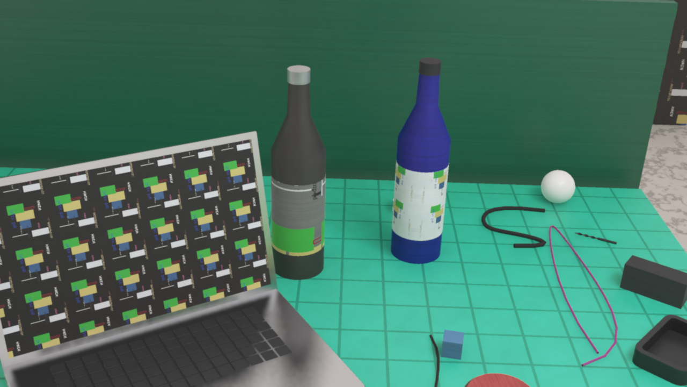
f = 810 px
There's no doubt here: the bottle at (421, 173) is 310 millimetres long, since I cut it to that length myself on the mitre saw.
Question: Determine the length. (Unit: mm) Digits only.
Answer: 310

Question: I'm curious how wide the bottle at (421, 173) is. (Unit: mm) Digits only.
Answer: 74

